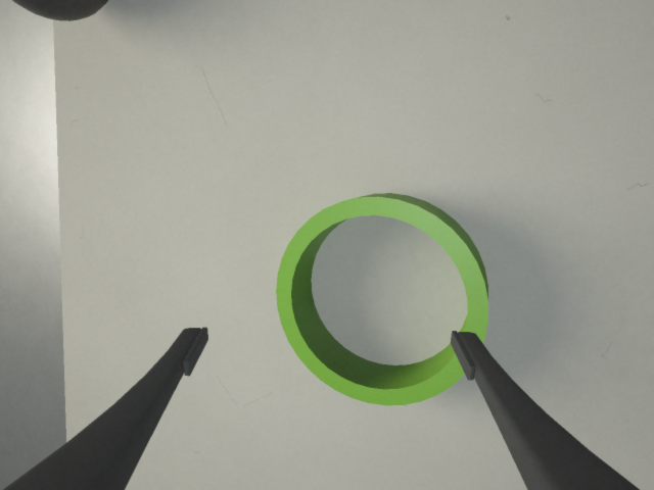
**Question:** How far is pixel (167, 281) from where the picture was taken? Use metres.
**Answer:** Depth: 0.248 m.

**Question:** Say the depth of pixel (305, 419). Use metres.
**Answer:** The depth is 0.232 m.

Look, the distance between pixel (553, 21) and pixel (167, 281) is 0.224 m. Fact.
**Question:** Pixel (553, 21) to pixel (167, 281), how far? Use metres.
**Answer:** I get 0.224 m.

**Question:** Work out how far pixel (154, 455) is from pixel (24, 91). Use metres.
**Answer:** It comes to 1.168 m.

